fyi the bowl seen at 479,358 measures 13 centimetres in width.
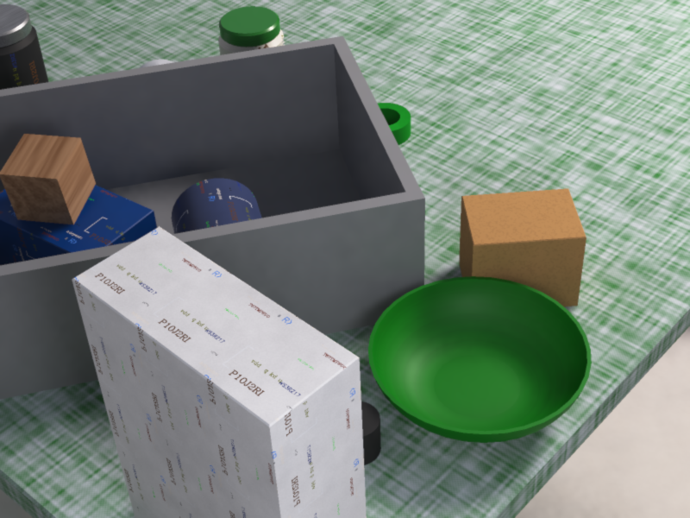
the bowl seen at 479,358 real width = 13 centimetres
